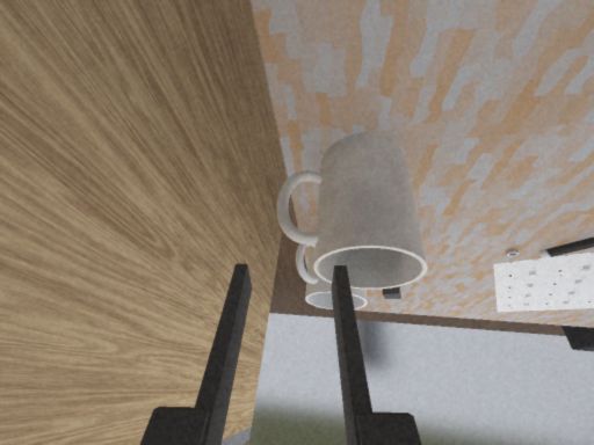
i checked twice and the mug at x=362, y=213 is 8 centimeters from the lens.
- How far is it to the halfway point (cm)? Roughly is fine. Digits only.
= 4
